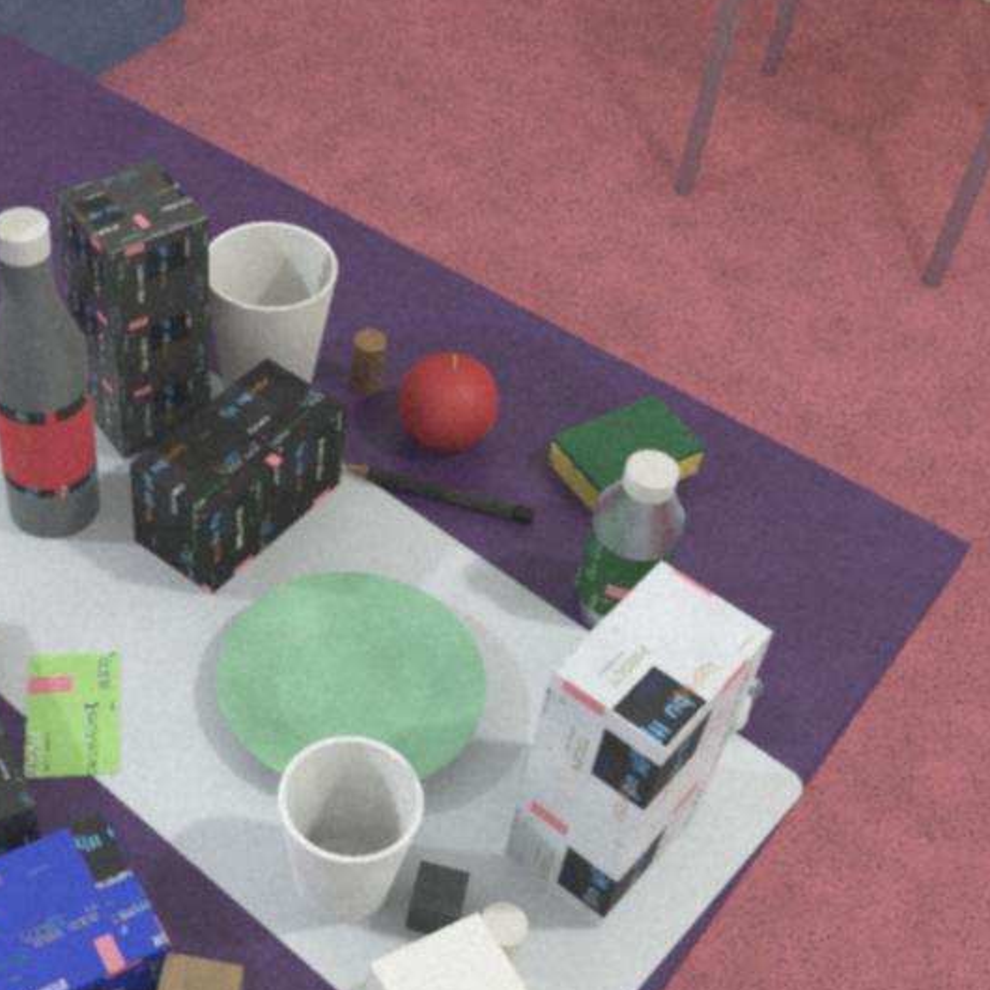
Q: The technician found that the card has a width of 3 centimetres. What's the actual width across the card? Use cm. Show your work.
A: Physical size = 3.0 cm (from the question)
No estimate is needed, so the answer is 3.0 cm.
